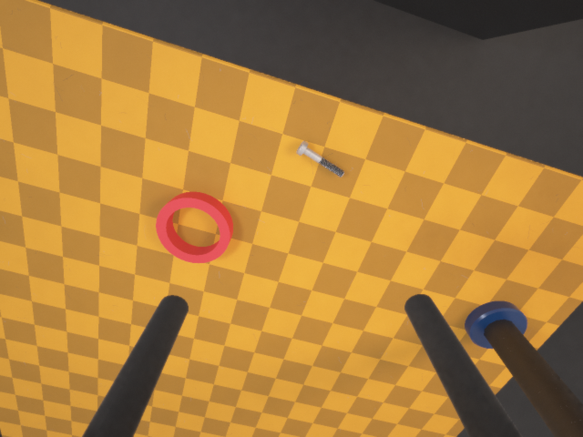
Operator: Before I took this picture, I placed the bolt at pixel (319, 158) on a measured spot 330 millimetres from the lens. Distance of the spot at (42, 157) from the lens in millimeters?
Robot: Approx. 351 millimetres
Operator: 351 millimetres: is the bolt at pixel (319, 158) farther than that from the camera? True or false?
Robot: False
